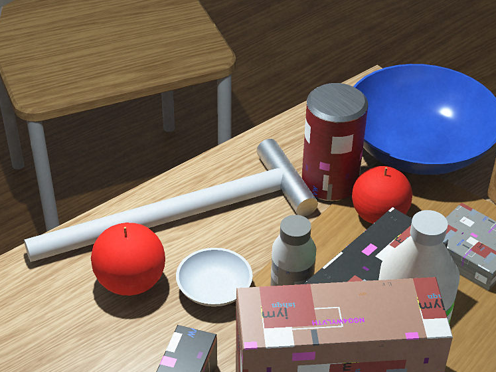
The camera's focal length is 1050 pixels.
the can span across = 0.065 meters.
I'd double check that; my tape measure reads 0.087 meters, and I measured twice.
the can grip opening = 0.087 meters.
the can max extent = 0.177 meters.
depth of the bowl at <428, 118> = 1.732 meters.
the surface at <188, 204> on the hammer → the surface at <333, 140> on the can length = 0.234 meters.
